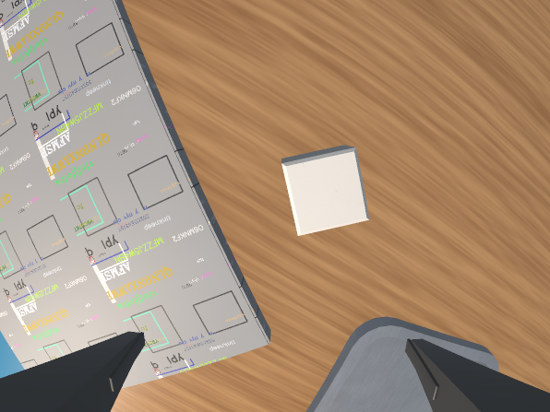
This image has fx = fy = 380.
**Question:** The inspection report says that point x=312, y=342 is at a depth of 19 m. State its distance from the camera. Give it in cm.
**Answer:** I think there's been a mix-up: it looks like 19.4 centimeters, not 19 m.

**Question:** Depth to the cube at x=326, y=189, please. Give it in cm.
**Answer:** Roughly 14.8 centimeters.

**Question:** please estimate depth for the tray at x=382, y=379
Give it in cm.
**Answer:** 19.6 centimeters, roughly.

